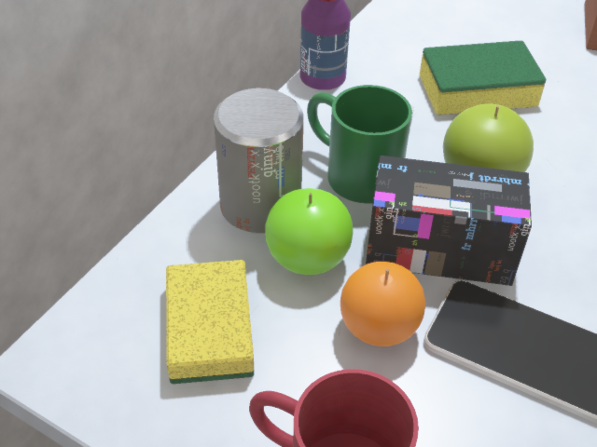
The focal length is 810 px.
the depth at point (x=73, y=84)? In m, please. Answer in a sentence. The z-distance from the camera to point (x=73, y=84) is 0.927 meters.
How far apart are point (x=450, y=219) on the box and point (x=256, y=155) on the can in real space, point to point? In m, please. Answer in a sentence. Point (x=450, y=219) on the box and point (x=256, y=155) on the can are 0.161 meters apart.
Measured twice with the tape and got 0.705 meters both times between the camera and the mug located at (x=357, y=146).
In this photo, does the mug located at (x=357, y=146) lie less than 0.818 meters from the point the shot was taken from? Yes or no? Yes.
